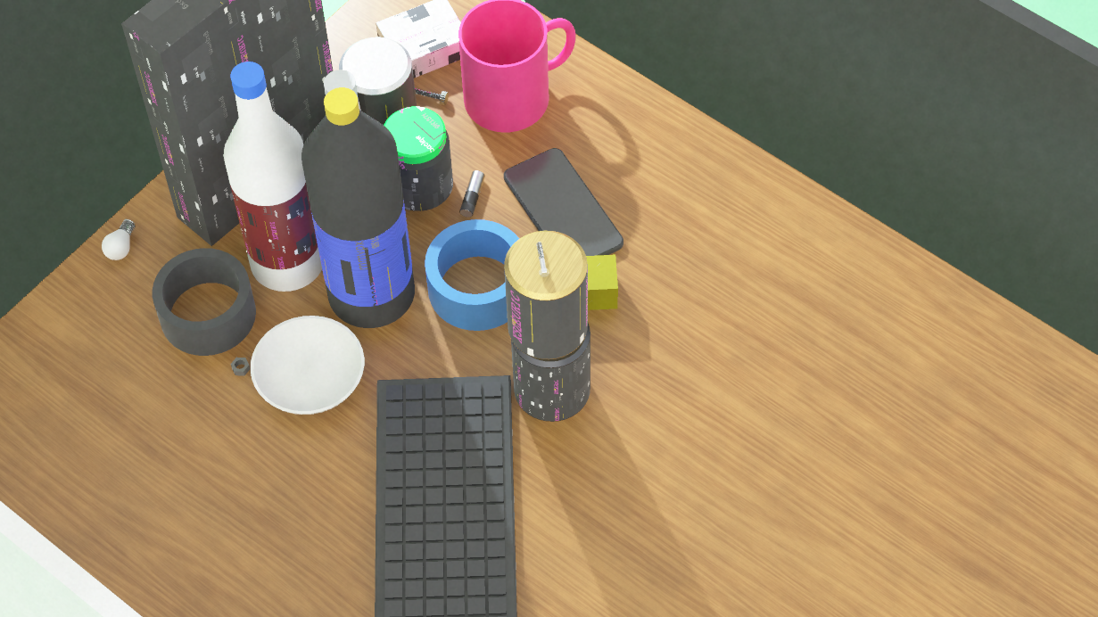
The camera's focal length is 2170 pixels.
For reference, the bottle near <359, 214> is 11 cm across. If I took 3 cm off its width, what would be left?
8 cm
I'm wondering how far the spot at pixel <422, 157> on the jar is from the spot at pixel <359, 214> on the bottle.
23 cm
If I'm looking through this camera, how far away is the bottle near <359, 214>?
257 cm
